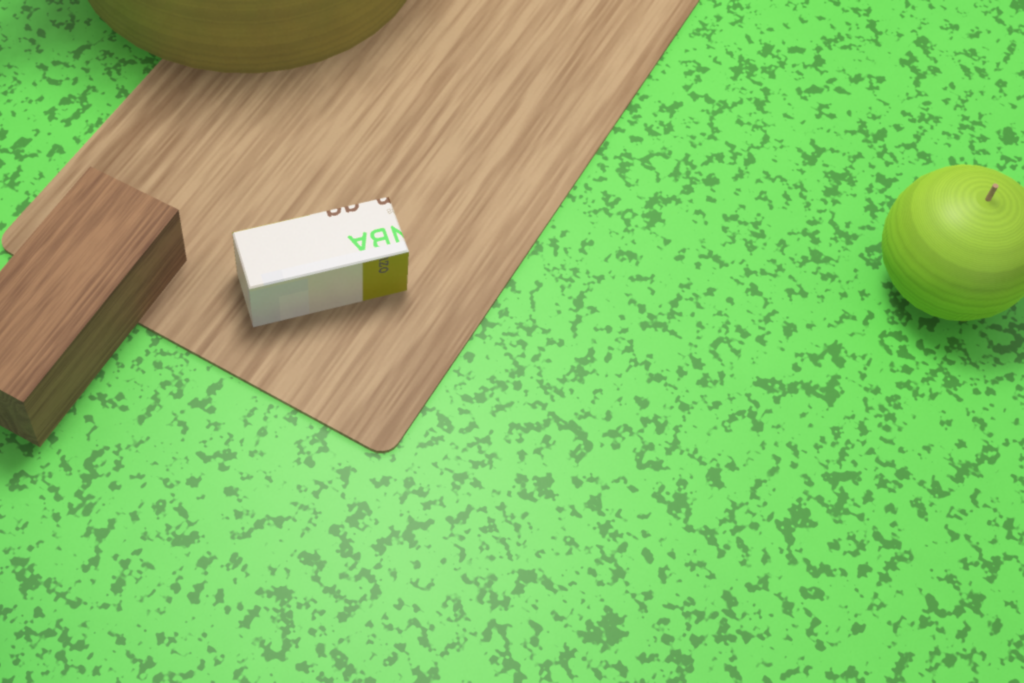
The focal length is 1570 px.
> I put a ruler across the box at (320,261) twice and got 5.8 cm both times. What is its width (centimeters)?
5.8 cm
